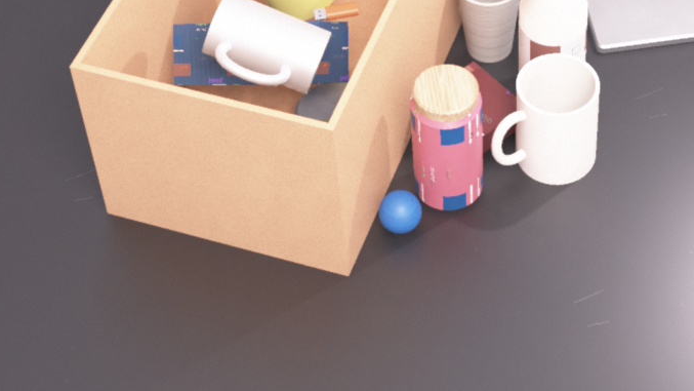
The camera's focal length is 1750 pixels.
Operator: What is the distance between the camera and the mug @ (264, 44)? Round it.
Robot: 1.7 m
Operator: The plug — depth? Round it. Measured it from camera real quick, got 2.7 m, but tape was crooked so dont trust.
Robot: 1.8 m
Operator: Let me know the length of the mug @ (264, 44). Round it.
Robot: 0.1 m
